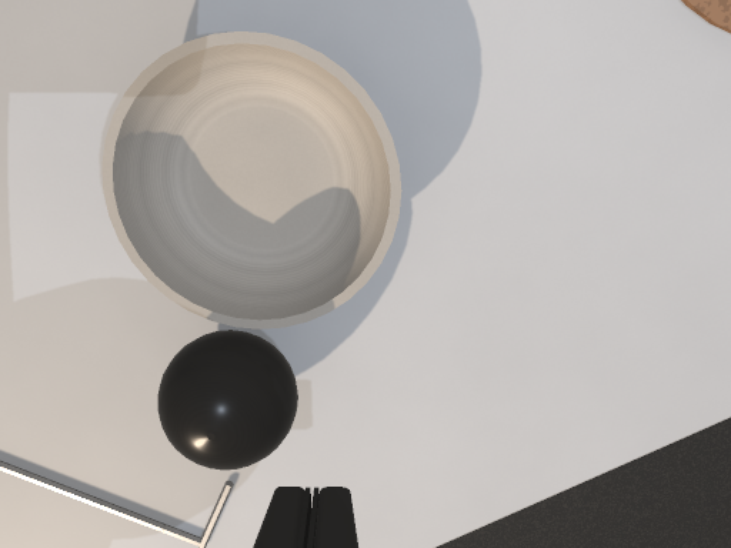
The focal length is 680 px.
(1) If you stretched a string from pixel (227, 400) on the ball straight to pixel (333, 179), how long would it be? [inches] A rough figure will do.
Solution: About 3 in.
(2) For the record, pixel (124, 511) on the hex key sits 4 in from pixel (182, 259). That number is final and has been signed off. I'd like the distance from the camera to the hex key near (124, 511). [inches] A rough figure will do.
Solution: About 9 in.
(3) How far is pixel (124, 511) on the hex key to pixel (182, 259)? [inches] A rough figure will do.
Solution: 4 in.
